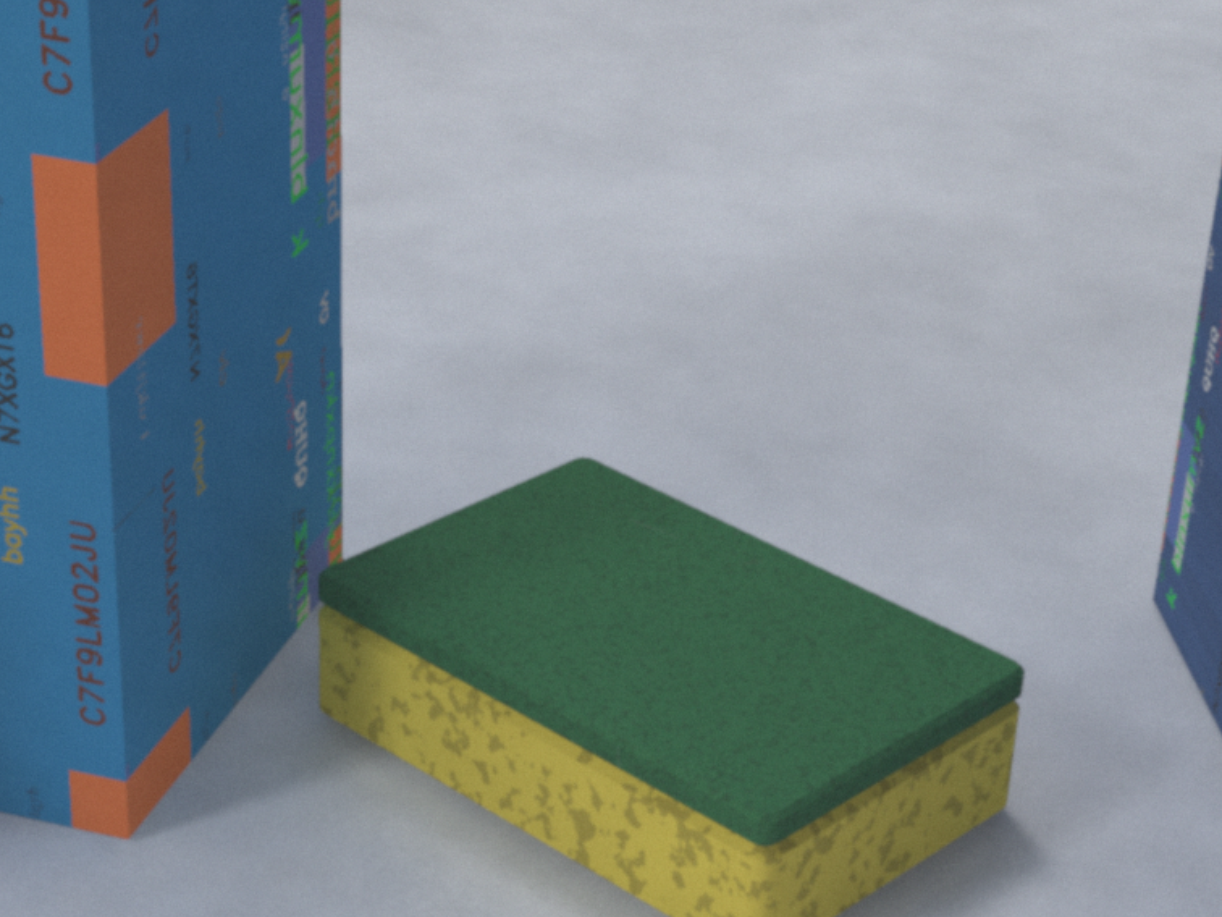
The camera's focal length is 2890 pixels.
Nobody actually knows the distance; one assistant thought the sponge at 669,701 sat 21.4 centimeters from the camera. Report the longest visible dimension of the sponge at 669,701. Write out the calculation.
Distance from the camera: about 48.3 cm
Endpoints: (352, 558), (948, 843)
Size in the image = sqrt((948 - 352)^2 + (843 - 558)^2) = 661 px
Actual size = distance from the camera * size in the image / focal length = 48.3 * 661 / 2890 = 11.0 cm
